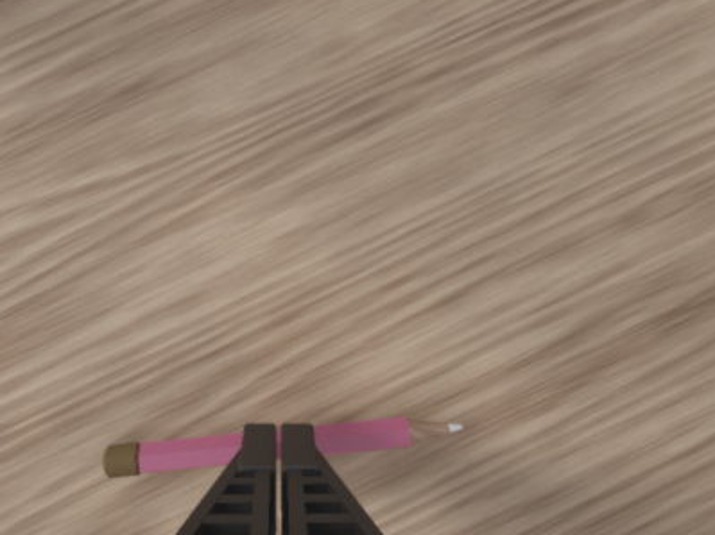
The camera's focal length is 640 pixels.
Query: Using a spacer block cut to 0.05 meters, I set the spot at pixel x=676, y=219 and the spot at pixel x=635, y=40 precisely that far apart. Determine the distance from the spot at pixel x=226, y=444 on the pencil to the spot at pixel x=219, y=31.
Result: ~0.109 meters
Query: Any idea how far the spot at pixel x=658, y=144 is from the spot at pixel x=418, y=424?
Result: ~0.1 meters
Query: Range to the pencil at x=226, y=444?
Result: ~0.169 meters
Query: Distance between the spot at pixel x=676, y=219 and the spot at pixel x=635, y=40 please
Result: 0.05 meters
